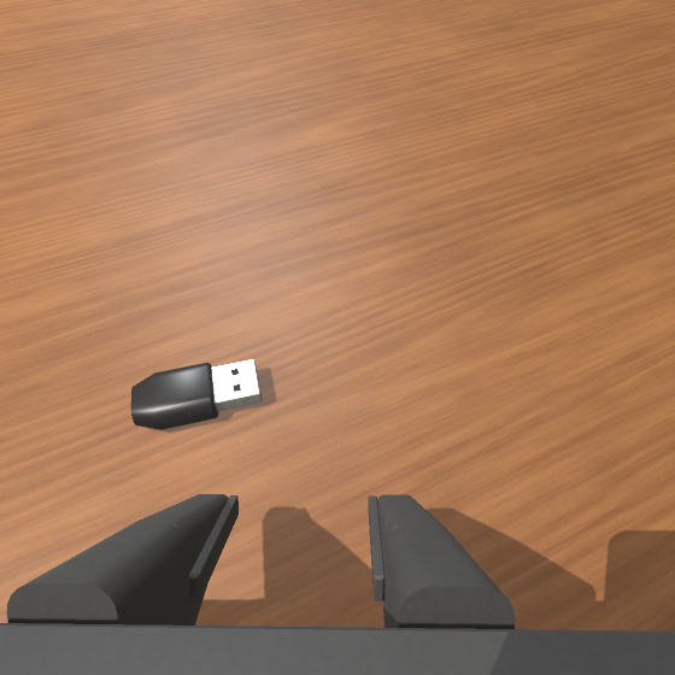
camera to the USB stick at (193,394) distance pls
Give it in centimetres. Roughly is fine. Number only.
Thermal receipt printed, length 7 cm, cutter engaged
13

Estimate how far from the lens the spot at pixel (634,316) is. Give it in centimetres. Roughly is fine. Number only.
15

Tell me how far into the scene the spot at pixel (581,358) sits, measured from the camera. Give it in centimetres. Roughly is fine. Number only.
14

